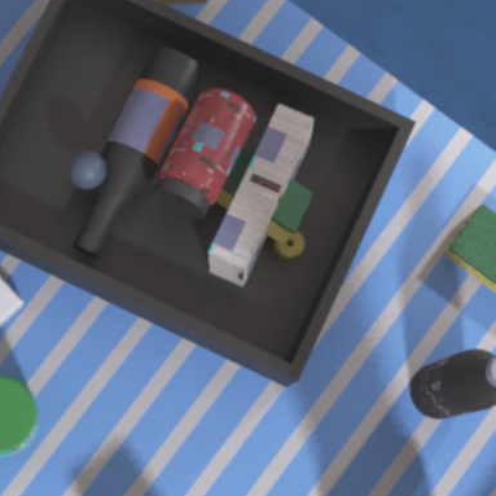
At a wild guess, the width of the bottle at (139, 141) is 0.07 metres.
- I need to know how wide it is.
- About 0.06 metres.
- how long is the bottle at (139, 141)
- About 0.24 metres.
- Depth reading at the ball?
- About 1.42 metres.
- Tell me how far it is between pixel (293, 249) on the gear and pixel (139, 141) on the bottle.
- About 0.2 metres.
